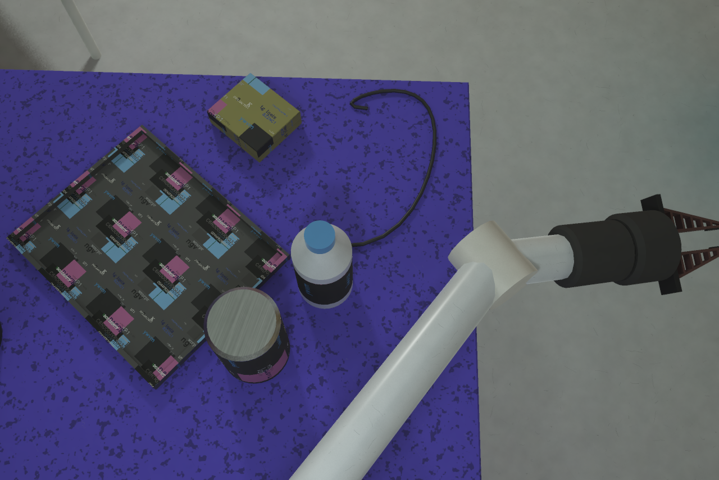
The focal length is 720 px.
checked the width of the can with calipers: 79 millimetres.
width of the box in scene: 103 millimetres.
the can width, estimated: 79 millimetres.
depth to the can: 769 millimetres.
